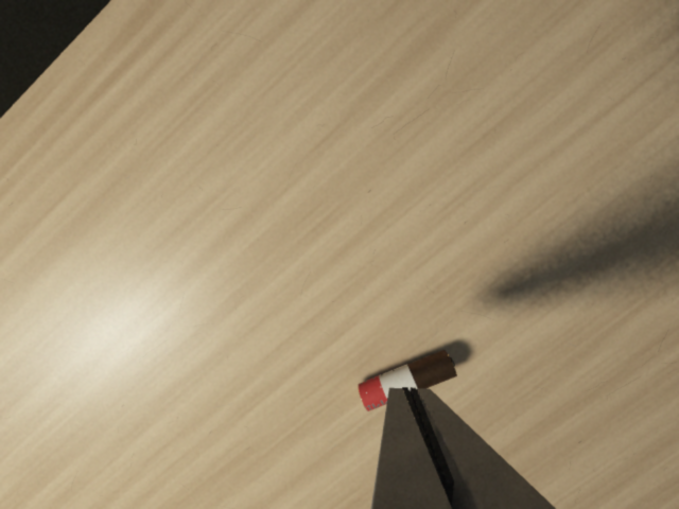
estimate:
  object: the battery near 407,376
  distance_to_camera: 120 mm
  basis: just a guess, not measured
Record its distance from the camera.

The depth is 158 mm.

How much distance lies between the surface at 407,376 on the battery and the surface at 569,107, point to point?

That's roughly 155 mm.

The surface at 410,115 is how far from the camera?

The surface at 410,115 sits about 153 mm away.

